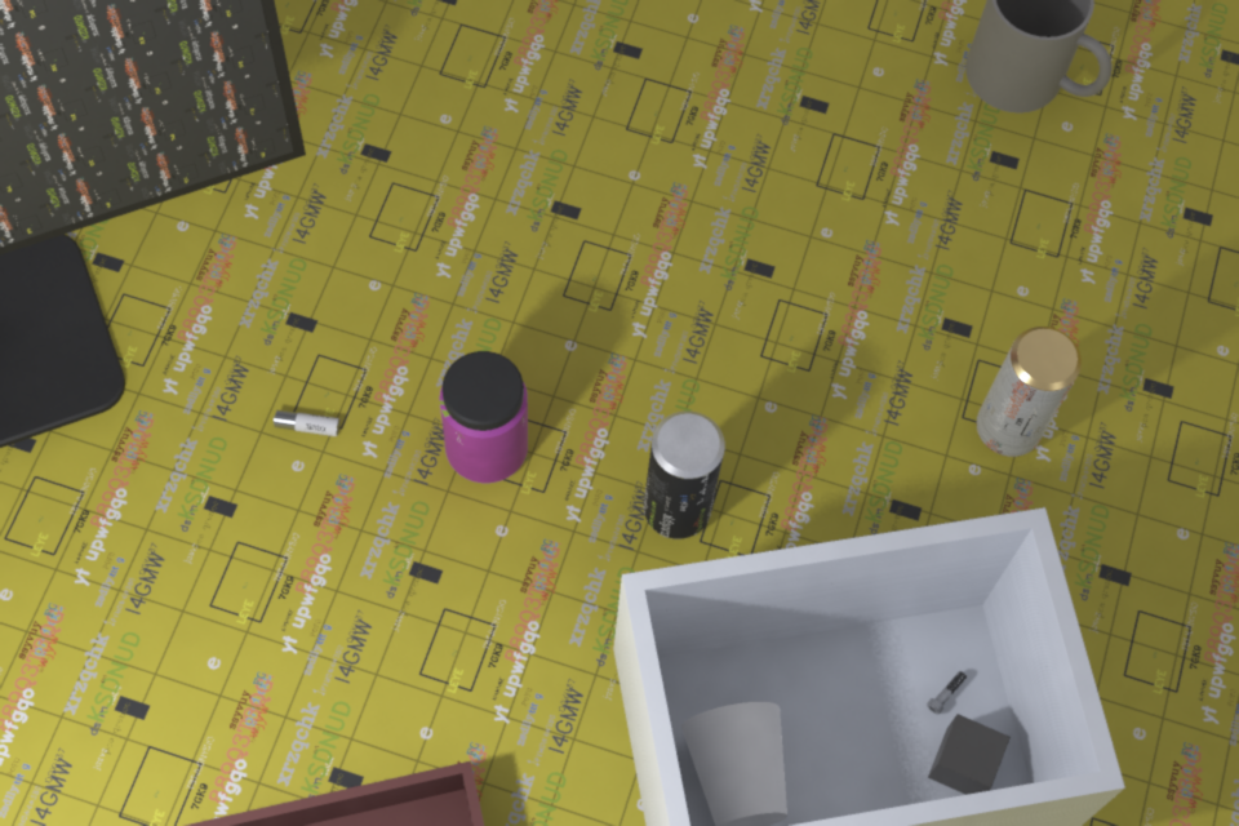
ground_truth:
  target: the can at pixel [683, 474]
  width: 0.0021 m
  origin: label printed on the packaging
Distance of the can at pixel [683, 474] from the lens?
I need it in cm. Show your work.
0.0021 m can't be right, so I'll go by the picture.
Real size: about 5.1 cm
Opposite edges: (648, 469), (717, 480)
Size in the image = sqrt((717 - 648)^2 + (480 - 469)^2) = 70 px
Focal length: about 1970 px
Depth = focal length * real size / size in the image = 1970 * 5.1 / 70 = 143.5 cm
